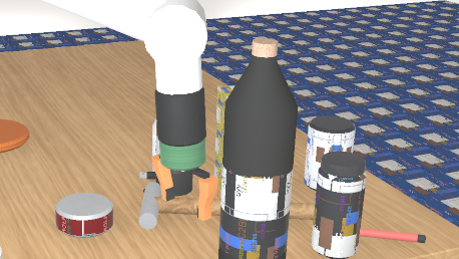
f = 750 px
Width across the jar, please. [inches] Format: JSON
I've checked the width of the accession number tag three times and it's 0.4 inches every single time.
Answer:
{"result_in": 2.5}
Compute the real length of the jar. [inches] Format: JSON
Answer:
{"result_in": 5.7}
